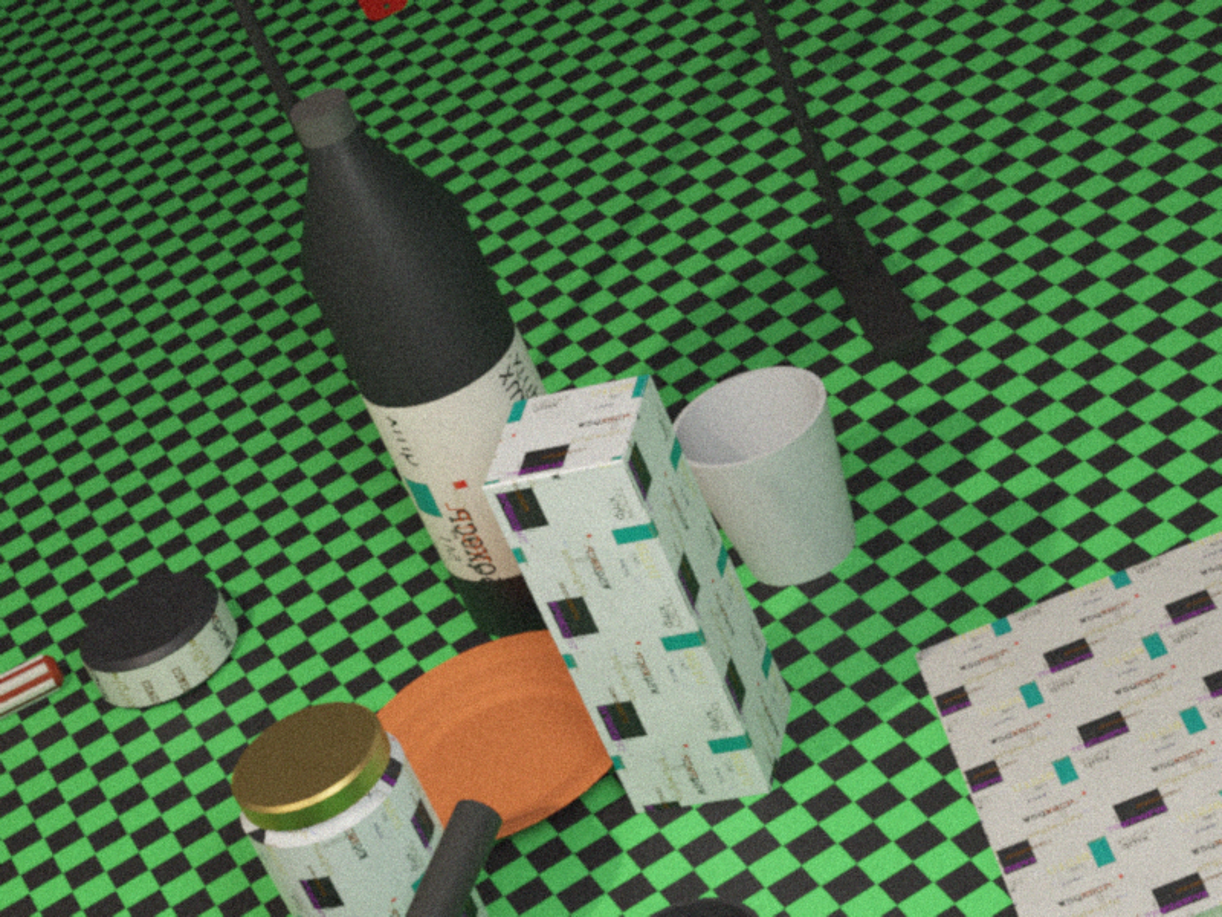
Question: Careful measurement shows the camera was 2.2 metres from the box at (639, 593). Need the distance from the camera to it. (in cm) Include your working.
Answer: Depth = 220.0 cm (as stated)
Answer: 220.0 cm
